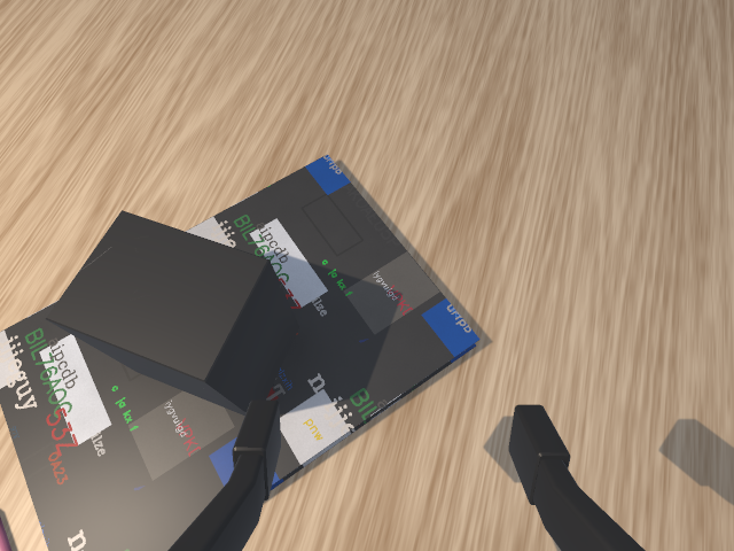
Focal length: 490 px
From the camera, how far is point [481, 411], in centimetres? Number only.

24.6

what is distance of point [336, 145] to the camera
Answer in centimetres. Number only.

32.5

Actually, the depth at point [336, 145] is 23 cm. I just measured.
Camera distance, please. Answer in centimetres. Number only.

23

